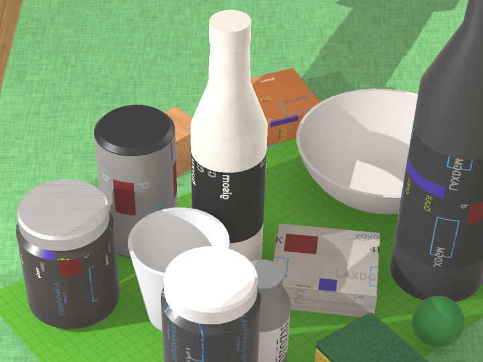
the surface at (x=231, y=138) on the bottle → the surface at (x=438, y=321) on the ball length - 21 cm.
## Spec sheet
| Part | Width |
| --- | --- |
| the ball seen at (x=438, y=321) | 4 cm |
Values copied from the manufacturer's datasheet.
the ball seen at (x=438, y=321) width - 4 cm.
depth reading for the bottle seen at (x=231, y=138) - 82 cm.
